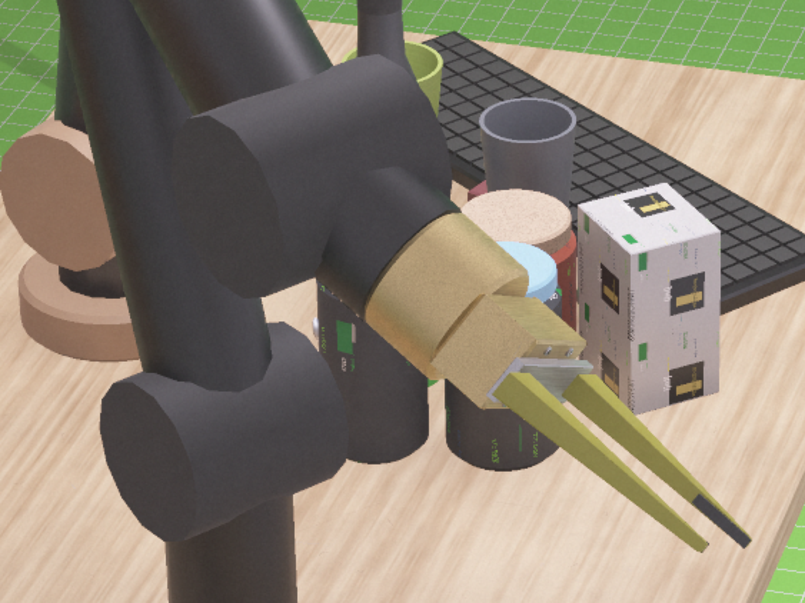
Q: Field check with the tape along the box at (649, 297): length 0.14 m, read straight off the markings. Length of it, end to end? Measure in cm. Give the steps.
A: True size = 14.0 cm (given)
So the length is 14.0 cm.
